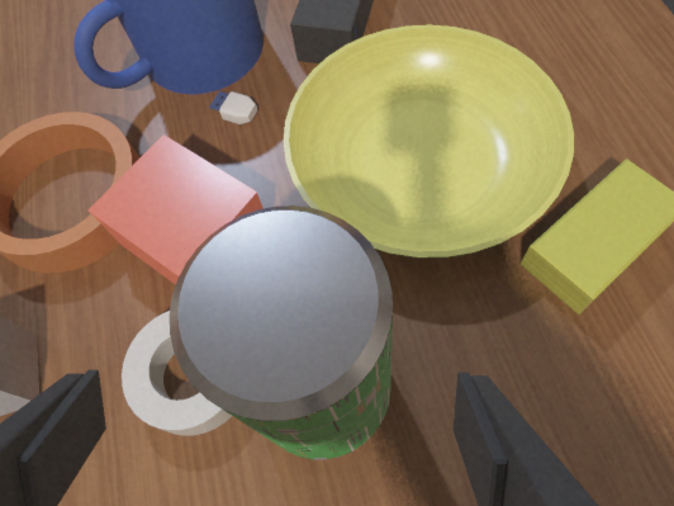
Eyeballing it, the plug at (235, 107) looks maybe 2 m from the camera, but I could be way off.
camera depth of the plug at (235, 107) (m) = 0.334
